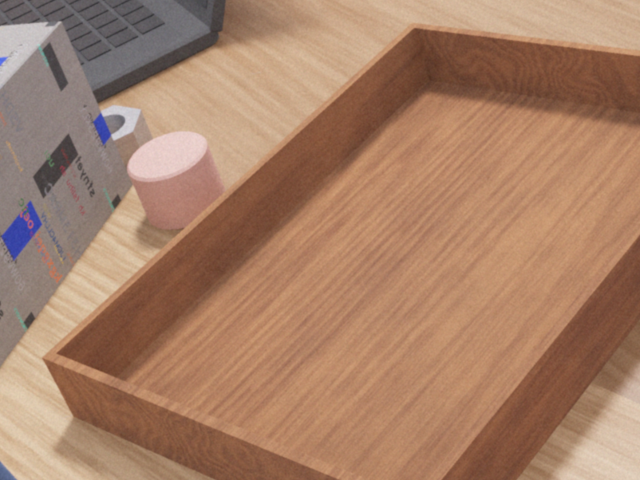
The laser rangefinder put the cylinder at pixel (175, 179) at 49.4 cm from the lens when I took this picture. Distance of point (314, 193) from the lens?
about 49.8 cm
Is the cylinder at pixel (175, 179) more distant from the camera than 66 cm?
no
